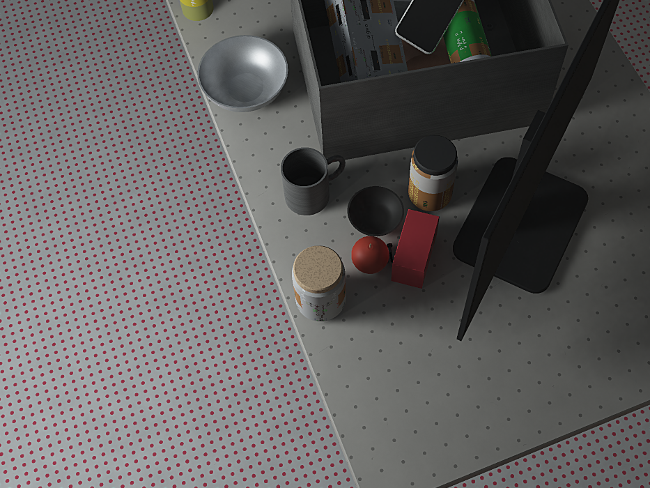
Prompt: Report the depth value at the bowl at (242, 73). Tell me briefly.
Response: It's roughly 5.7 ft from the lens.

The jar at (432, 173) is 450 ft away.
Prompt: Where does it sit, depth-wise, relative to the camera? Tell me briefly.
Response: That 450 ft doesn't fit this picture. I'd estimate 4.9 ft.

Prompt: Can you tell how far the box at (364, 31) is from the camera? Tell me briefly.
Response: Maybe 5 ft.

